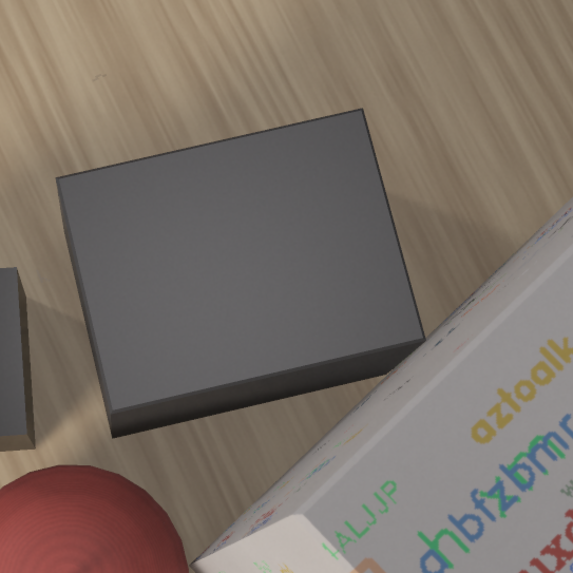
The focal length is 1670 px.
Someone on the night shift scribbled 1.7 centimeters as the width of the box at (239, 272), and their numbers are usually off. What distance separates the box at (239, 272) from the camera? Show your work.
Physical size ~ 8.3 cm
Endpoints: (82, 308), (397, 234)
Apparent size = sqrt((397 - 82)**2 + (308 - 234)**2) = 324 px
Depth = focal length * physical size / apparent size = 1670 * 8.3 / 324 = 42.8 cm
